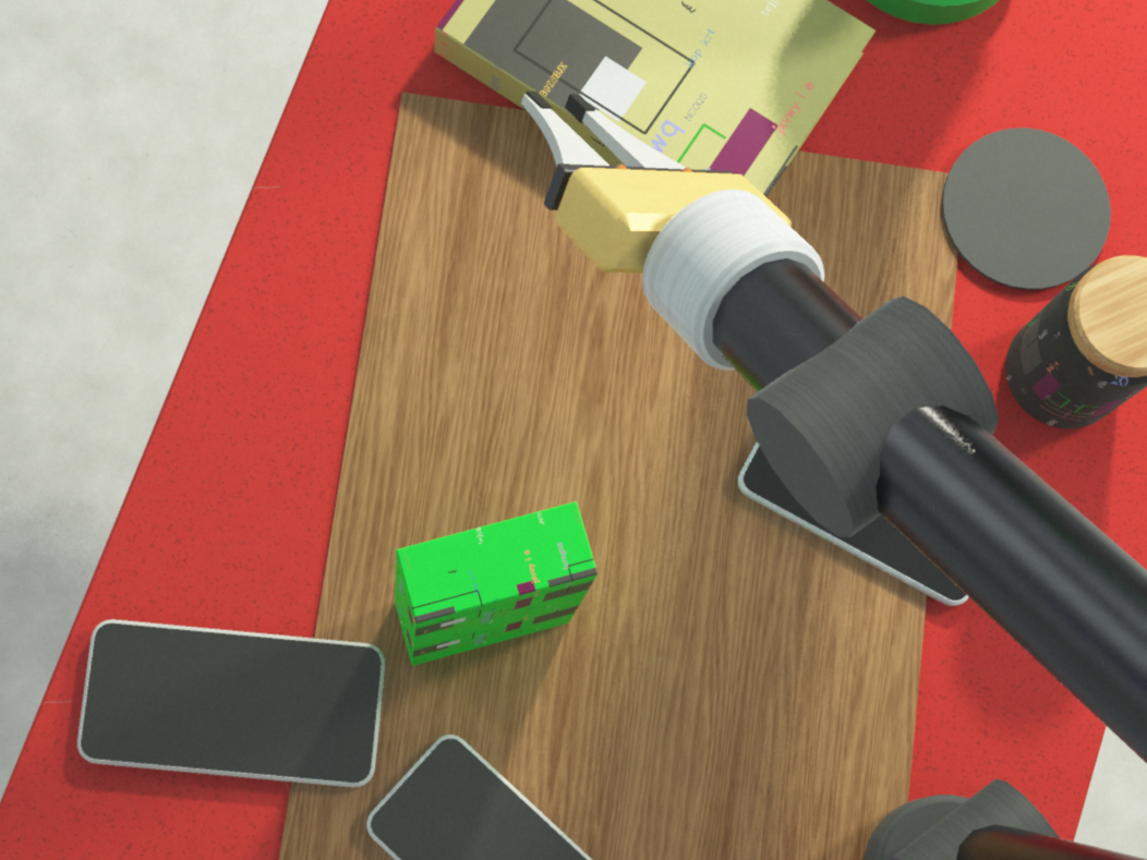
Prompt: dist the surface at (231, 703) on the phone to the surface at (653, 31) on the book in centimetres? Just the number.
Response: 44.6

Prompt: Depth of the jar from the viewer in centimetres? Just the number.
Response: 113.5

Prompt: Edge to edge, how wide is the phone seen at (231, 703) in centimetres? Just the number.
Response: 7.7

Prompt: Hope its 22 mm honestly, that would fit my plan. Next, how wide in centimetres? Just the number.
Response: 7.7

